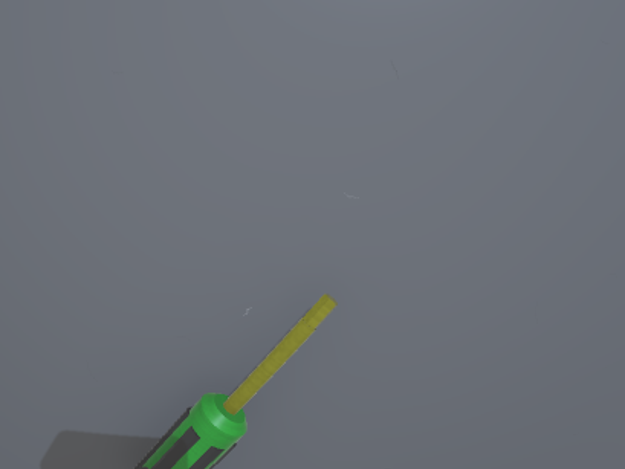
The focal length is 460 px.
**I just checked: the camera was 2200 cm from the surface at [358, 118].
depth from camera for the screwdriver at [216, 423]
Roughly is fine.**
13 cm

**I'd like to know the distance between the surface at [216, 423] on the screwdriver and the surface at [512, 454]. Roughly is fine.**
13 cm

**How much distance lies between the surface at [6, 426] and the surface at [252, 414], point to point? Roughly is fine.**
10 cm

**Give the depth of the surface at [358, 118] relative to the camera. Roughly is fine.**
I think there's been a mix-up: it looks like 13 cm, not 2200 cm.

